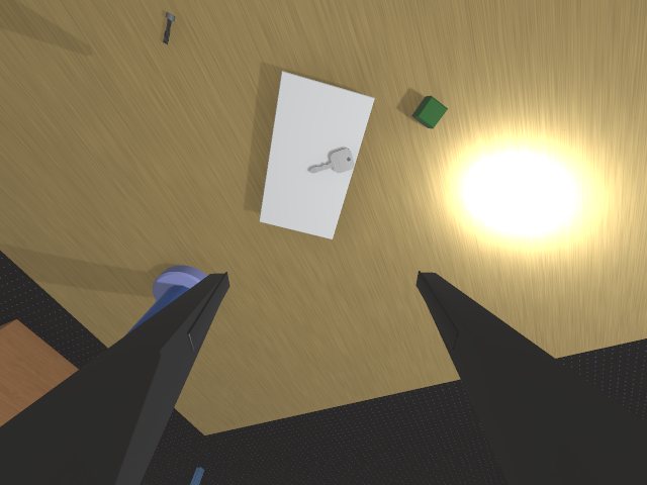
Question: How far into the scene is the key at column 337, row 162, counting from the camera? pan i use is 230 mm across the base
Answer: 283 mm.

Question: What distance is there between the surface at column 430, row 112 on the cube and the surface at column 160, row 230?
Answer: 366 mm.

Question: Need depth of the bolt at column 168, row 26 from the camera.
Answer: 255 mm.

